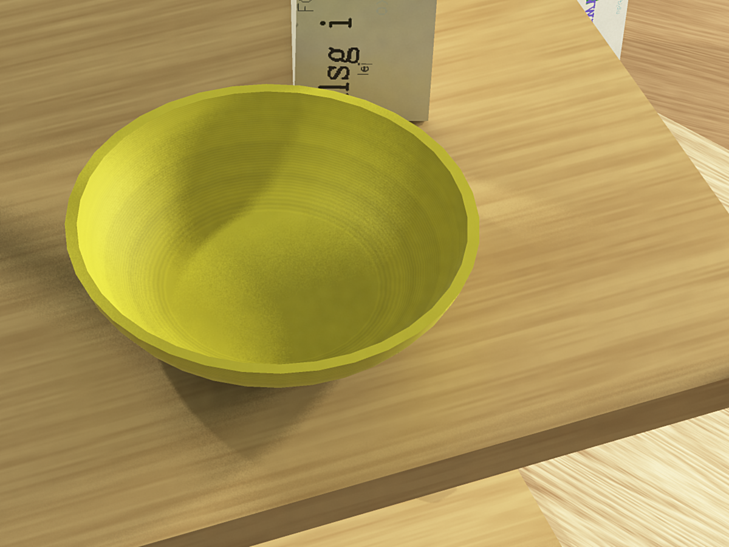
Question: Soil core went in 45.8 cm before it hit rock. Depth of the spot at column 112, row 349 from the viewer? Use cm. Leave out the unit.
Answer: 64.1

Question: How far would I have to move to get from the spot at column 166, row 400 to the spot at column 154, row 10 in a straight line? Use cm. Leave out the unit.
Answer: 15.3

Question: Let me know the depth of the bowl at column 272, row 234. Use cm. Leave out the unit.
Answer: 66.7

